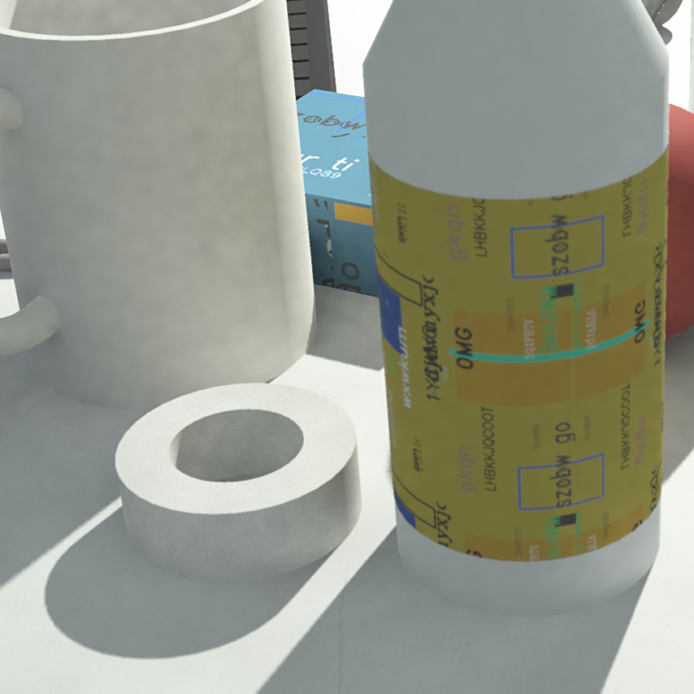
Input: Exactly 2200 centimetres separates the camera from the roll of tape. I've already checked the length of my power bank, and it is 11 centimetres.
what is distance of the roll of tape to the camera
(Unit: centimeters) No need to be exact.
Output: About 37 centimetres, going by the photo. Is 2200 centimetres a typo?
